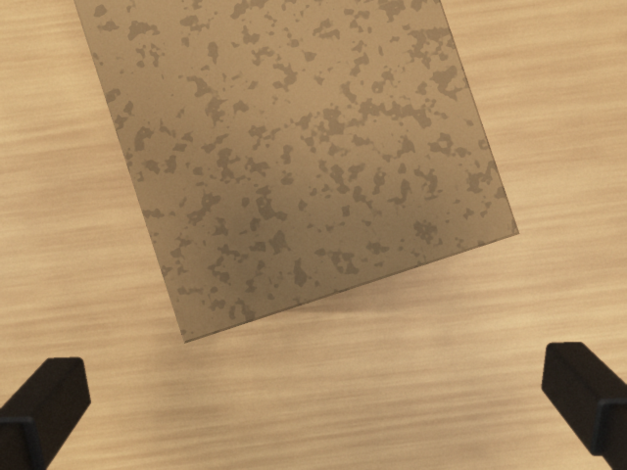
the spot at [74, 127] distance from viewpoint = 21 centimeters
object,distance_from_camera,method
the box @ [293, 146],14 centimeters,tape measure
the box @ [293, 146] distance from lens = 14 centimeters
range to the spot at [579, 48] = 20 centimeters
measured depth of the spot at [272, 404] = 20 centimeters
